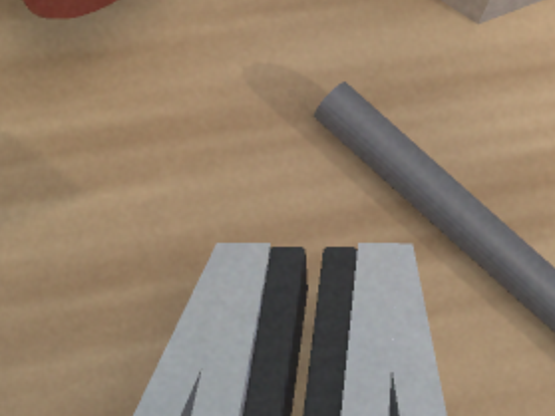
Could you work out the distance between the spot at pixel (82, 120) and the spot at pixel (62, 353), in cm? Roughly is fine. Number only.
2
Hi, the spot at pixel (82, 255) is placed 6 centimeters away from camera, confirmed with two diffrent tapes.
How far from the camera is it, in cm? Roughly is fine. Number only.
6
